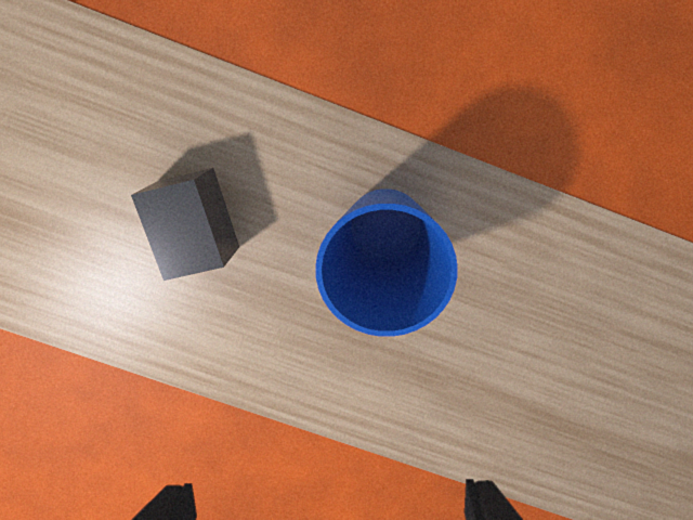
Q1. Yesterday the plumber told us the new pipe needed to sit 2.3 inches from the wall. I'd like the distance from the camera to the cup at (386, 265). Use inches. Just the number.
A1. 13.6

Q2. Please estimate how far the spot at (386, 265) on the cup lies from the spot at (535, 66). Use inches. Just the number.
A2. 5.6

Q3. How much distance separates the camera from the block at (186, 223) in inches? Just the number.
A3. 12.5

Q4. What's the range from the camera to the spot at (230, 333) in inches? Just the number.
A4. 14.9

